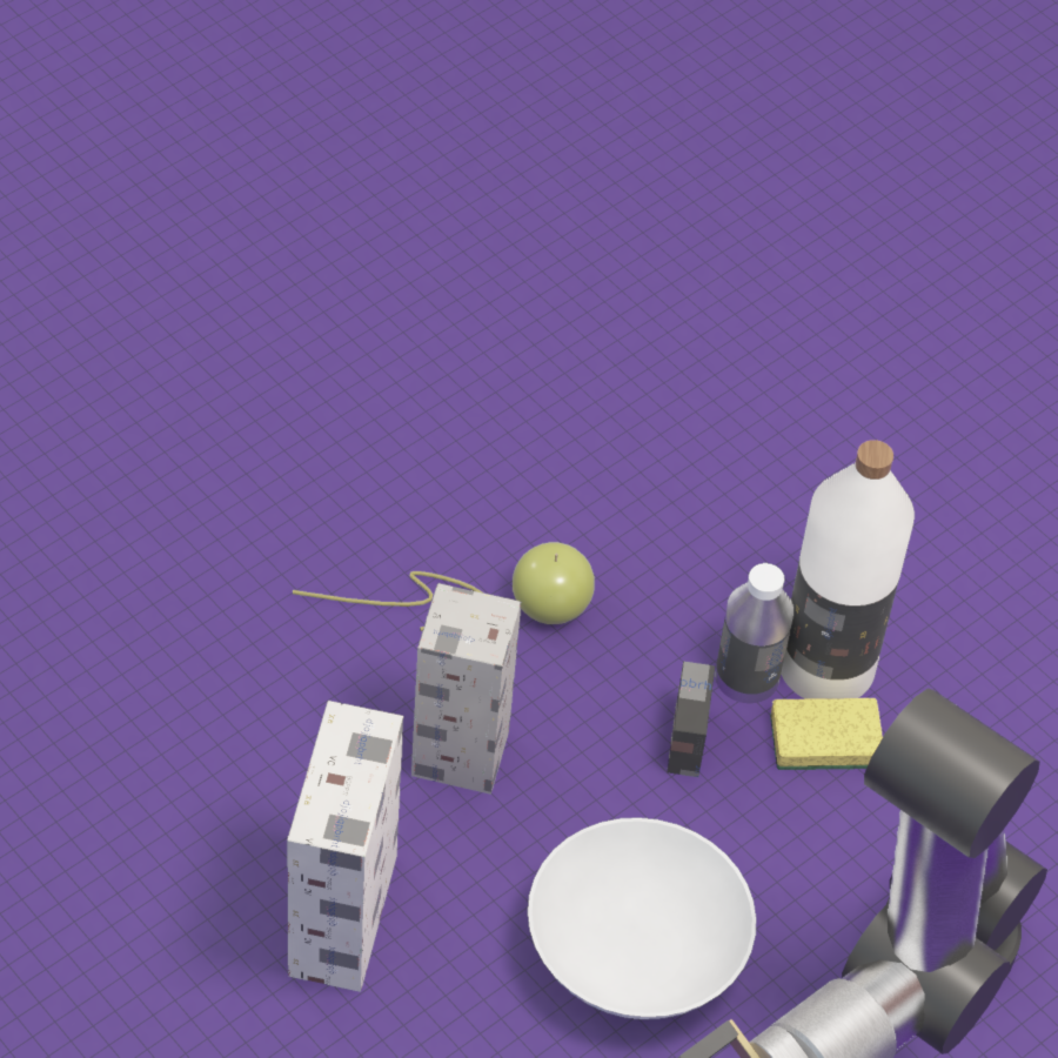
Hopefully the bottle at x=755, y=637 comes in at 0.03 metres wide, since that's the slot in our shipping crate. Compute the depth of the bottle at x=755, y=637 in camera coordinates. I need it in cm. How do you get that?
Real size ~ 5.7 cm
Edges: (724, 627), (787, 639)
Size in the image = sqrt((787 - 724)**2 + (639 - 627)**2) = 64 px
Focal length ~ 3210 px
Depth = focal length * real size / size in the image = 3210 * 5.7 / 64 = 285.9 cm
